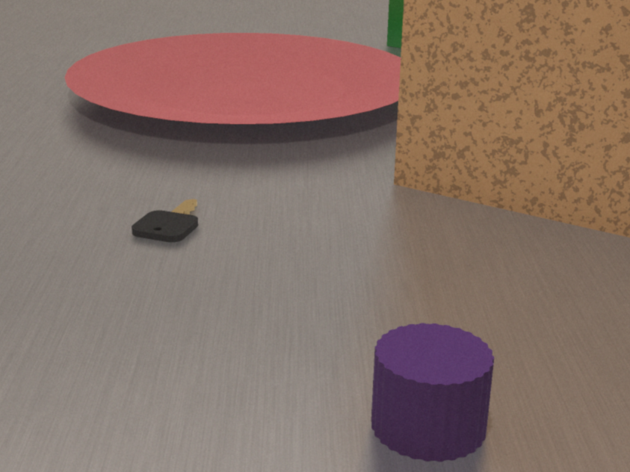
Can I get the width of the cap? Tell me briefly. Probably around 3.8cm.
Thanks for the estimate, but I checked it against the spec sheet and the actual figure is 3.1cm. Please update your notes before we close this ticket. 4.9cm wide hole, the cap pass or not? Yes.
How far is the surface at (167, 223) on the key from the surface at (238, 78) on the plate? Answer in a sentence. I get 22.8cm.
